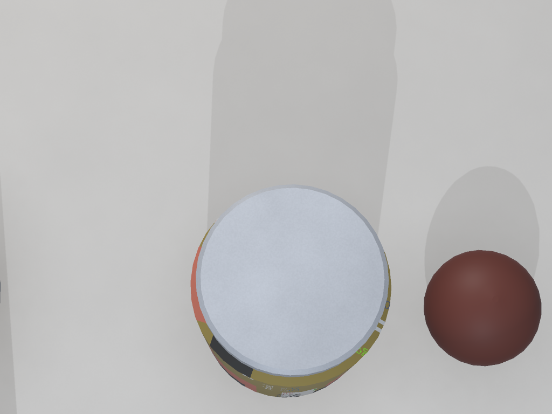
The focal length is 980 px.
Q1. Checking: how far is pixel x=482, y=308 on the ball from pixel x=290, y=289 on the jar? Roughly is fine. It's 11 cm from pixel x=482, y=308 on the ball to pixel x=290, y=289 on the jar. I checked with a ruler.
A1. 11 cm

